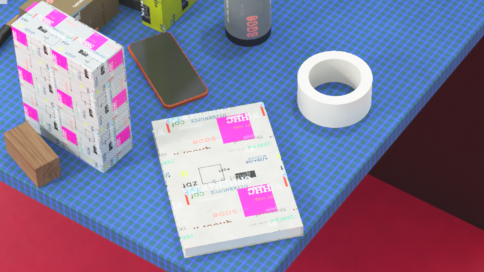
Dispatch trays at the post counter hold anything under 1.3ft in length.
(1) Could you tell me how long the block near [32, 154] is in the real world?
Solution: About 0.3ft, I think.
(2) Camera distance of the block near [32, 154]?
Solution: Estimated at 7.7ft.
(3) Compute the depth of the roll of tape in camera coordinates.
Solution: The depth is 7.9ft.
